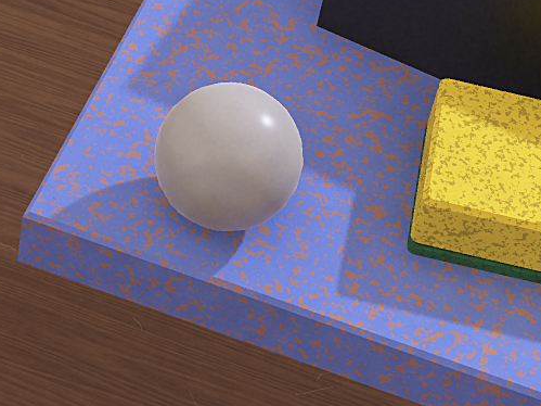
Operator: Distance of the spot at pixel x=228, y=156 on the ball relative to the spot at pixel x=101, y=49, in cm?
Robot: 124.1
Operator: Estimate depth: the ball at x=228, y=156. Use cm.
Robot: 77.8
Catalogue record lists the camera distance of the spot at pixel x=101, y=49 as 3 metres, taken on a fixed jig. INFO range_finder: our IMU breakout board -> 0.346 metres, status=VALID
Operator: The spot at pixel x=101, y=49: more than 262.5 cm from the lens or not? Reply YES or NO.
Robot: YES
